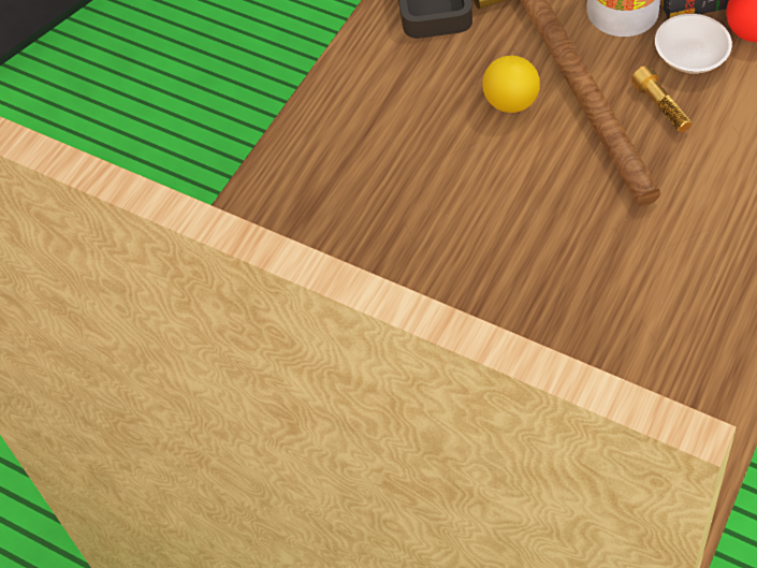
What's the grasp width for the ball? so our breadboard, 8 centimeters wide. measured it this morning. 5 centimeters
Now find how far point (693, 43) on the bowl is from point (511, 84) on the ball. 21 centimeters
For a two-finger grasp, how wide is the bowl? 8 centimeters
